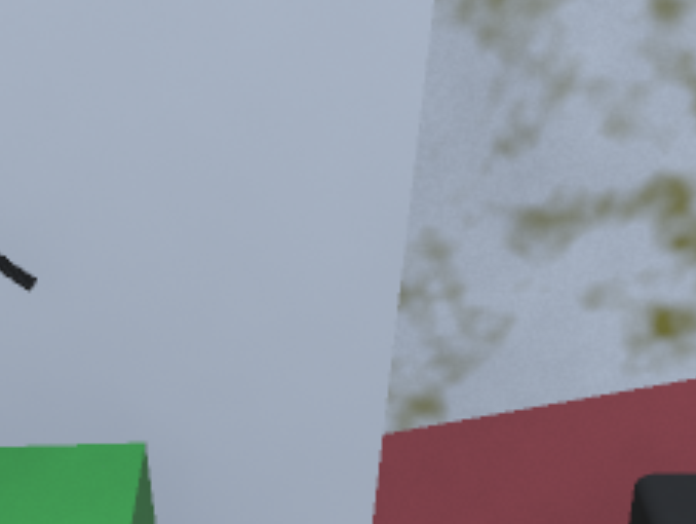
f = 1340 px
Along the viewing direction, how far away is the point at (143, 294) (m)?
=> 0.241 metres.
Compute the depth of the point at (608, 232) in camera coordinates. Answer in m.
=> Close to 0.239 metres.
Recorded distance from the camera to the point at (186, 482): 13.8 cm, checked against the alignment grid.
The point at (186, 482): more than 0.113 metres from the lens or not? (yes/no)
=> Yes
